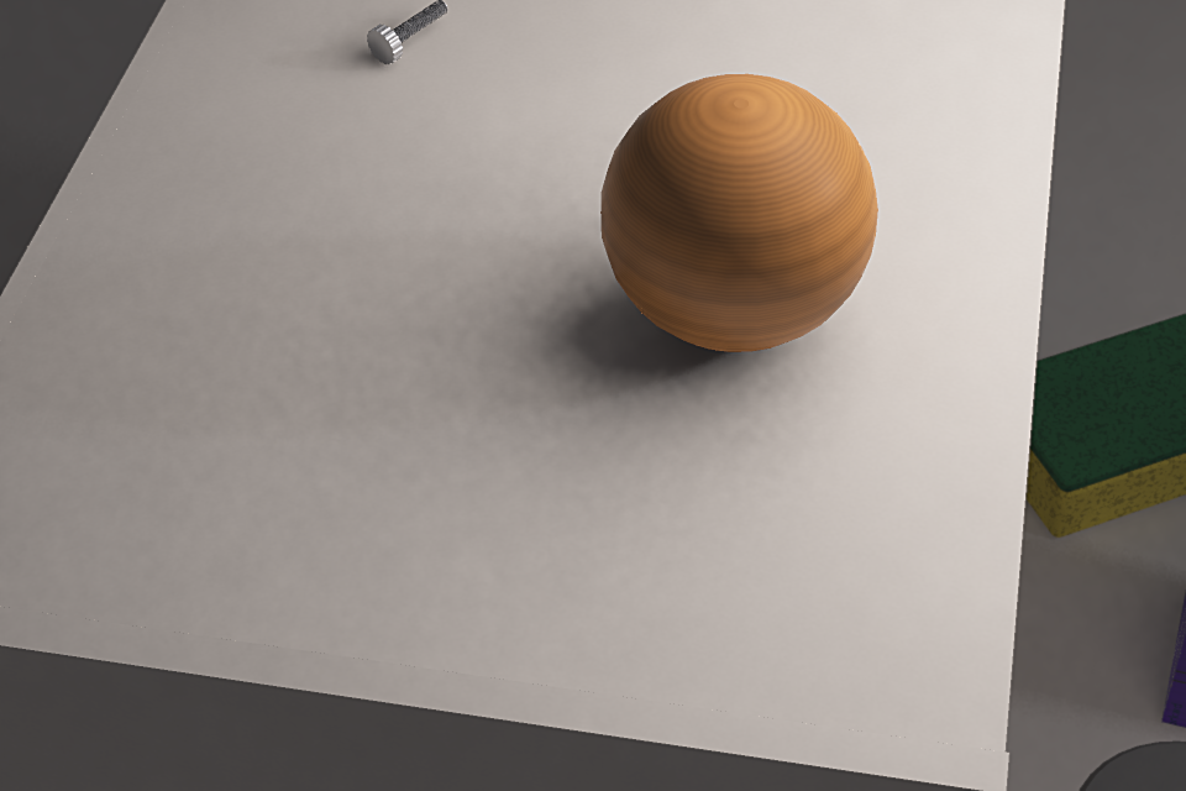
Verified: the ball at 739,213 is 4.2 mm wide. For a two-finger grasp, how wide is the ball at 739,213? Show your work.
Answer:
4.2 mm can't be right, so I'll go by the picture.
Depth ≈ 32.7 cm
Edge pixels: (601, 213), (877, 213)
Size in the image = 877 - 601 = 276 px
Focal length ≈ 2160 px
True size = depth × size in the image / focal length = 32.7 × 276 / 2160 = 4.2 cm
